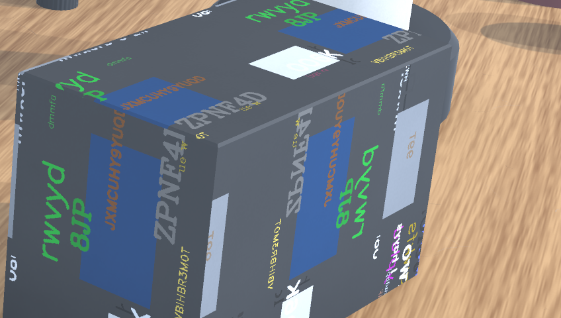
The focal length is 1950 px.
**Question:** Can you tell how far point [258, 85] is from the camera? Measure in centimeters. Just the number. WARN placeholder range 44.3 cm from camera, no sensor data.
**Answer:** 57.4

